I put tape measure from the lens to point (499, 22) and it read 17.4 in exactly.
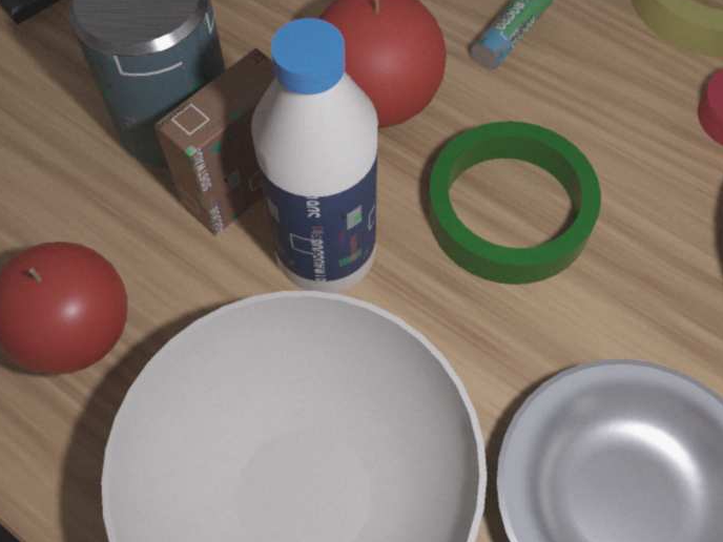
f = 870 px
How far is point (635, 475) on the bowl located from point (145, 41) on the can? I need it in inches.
10.2 in.
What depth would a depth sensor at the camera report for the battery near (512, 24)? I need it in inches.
17.4 in.
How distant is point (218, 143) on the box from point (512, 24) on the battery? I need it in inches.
6.9 in.
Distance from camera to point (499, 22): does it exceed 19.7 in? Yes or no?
No.
